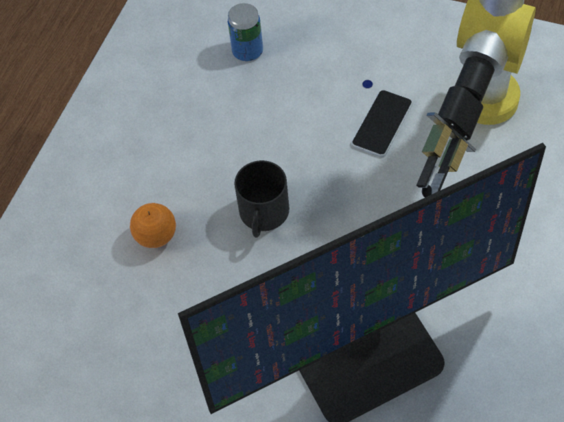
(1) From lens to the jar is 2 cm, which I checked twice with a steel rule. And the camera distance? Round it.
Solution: 2 cm can't be right. It looks like about 2 m.
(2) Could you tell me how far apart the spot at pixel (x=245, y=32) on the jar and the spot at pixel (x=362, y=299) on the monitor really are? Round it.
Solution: Approximately 0.7 m
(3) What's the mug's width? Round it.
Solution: Approximately 0.1 m
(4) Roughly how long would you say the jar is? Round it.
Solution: Approximately 0.1 m
